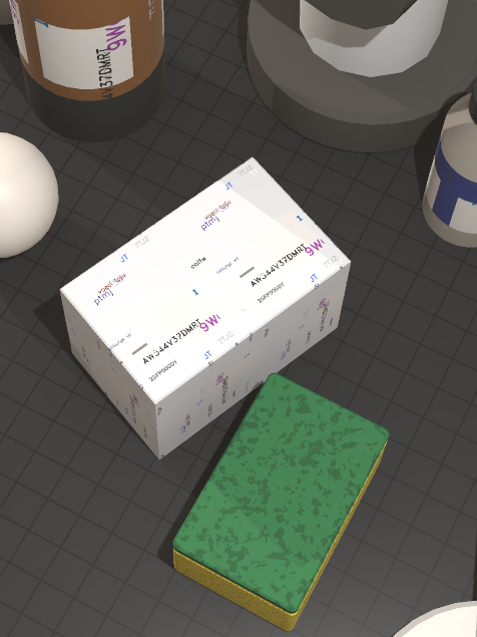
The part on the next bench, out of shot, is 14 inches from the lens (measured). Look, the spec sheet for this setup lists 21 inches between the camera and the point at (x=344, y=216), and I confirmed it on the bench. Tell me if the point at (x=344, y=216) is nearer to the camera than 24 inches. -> Yes.
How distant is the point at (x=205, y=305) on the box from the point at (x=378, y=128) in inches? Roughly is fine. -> 4 inches.
